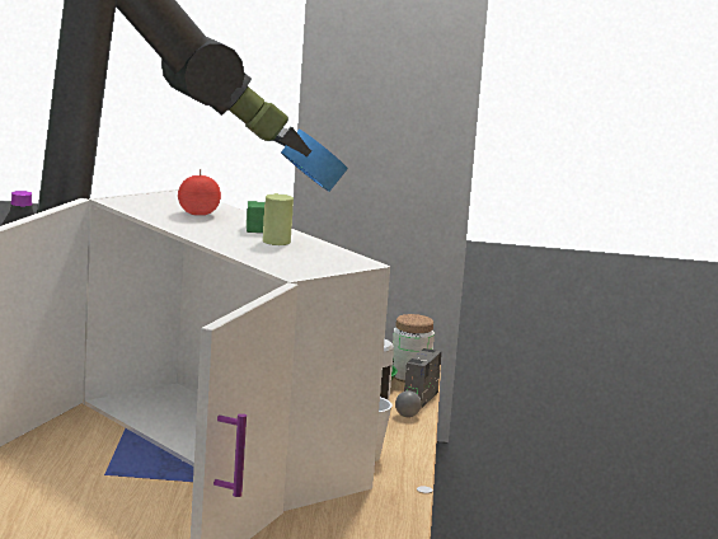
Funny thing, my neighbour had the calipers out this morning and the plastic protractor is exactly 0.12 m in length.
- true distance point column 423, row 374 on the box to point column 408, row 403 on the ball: 0.07 m
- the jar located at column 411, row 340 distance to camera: 2.9 m
